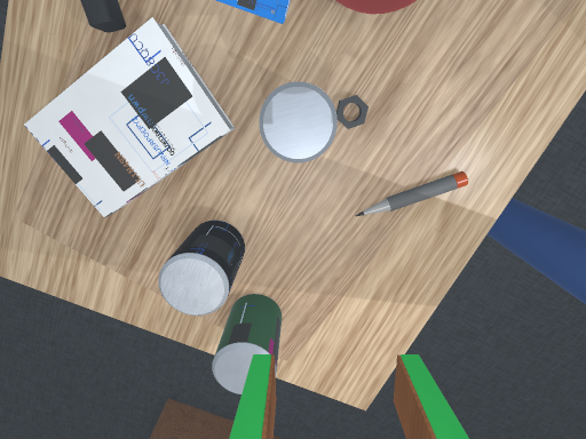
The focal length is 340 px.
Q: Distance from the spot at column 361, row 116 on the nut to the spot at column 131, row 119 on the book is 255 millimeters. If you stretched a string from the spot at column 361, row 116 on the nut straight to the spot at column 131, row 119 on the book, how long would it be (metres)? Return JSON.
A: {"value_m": 0.255}
